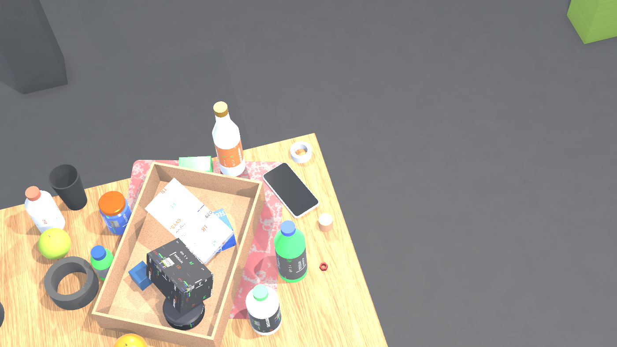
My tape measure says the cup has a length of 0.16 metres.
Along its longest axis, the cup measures 0.16 metres.
